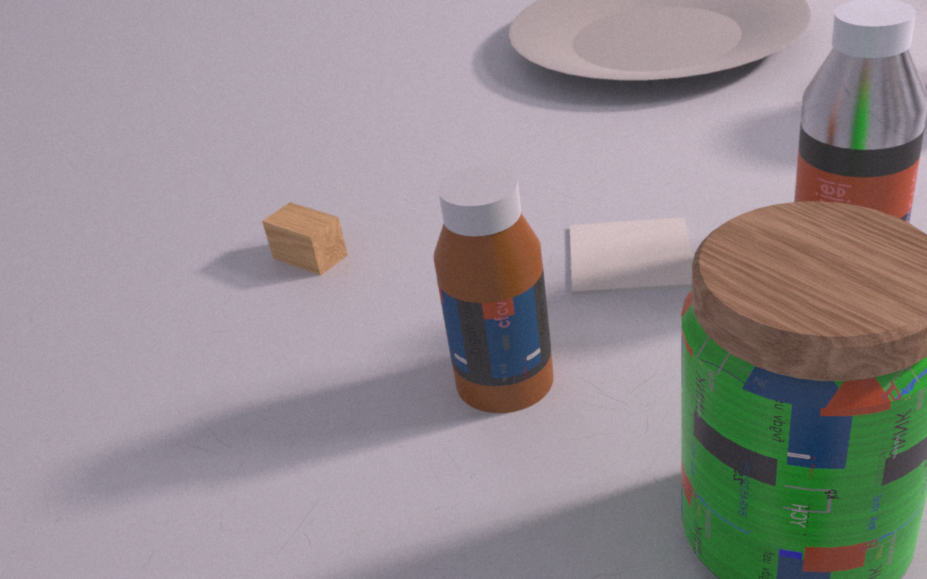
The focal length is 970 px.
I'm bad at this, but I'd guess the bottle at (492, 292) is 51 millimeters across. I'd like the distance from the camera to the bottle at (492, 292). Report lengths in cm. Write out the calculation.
Real size ≈ 4.1 cm
Endpoints: (440, 298), (544, 280)
Size in the image = √((544 − 440)² + (298 − 280)²) = 106 px
Distance from the camera = focal length × real size ÷ size in the image = 970 × 4.1 ÷ 106 = 37.5 cm
